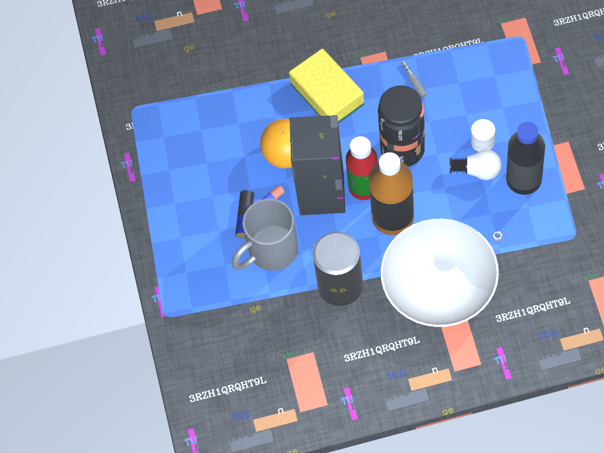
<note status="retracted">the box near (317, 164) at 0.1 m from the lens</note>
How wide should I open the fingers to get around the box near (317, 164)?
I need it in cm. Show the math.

Depth ≈ 269.2 cm
Edge pixels: (292, 166), (342, 163)
Apparent size = √((342 − 292)² + (166 − 163)²) = 50 px
Focal length ≈ 1910 px
True size = depth × apparent size ÷ focal length = 269.2 × 50 ÷ 1910 = 7.0 cm
